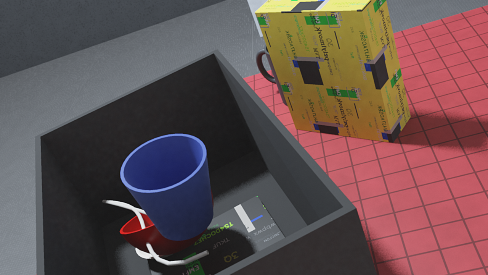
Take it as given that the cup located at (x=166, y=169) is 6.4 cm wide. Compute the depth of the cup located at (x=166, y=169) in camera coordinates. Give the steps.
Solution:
Actual span = 6.4 cm (your figure)
Edge pixels: (143, 209), (207, 162)
Span in pixels = √((207 - 143)² + (209 - 162)²) = 79 px
Focal length ≈ 560 px
Distance = focal length × actual span / span in pixels = 560 × 6.4 / 79 = 45.4 cm
